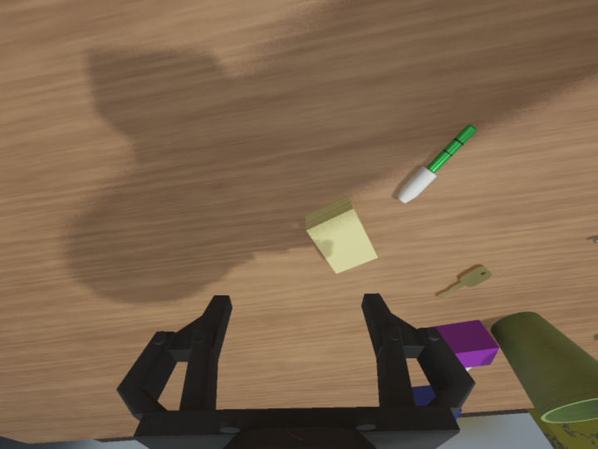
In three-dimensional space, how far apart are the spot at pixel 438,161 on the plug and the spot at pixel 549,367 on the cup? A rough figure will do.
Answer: 23cm.
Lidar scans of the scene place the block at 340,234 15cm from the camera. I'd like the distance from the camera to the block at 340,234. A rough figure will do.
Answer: 15cm.
